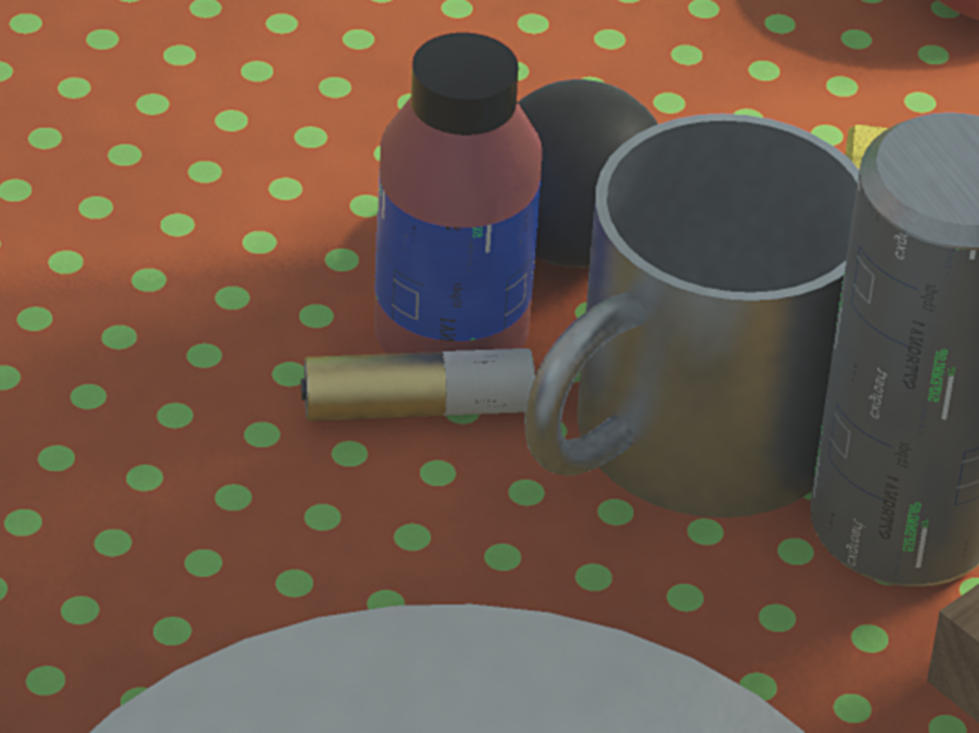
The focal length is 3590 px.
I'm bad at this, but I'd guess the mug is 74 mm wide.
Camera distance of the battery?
About 1024 mm from the camera.
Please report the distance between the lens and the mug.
Depth: 977 mm.
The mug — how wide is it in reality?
roughly 70 mm
